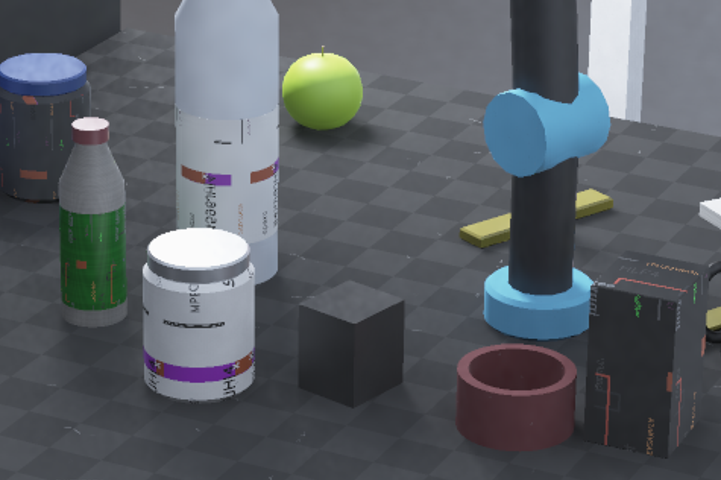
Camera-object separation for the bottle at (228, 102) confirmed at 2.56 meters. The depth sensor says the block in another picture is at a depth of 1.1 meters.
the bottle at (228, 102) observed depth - 2.56 meters
